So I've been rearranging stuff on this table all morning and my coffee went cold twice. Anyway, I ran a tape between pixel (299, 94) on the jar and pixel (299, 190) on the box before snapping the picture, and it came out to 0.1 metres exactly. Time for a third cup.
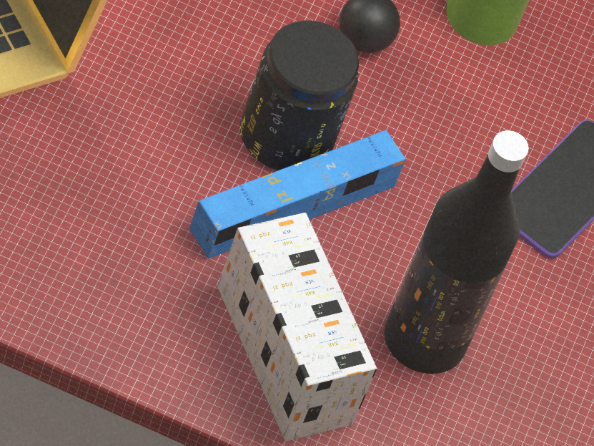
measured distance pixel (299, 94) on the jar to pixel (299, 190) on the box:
0.1 metres.
